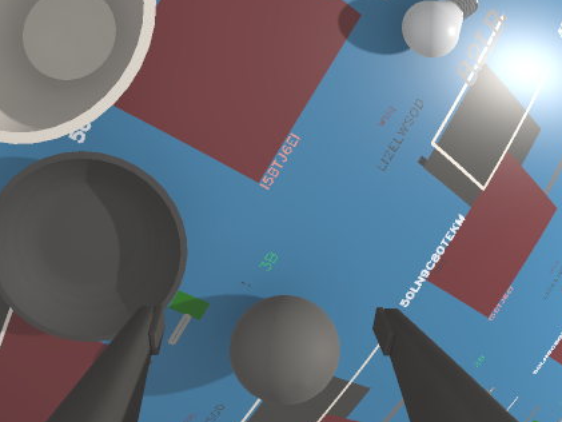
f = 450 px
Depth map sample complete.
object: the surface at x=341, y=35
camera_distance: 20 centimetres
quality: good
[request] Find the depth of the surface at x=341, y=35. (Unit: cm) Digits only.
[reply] 20
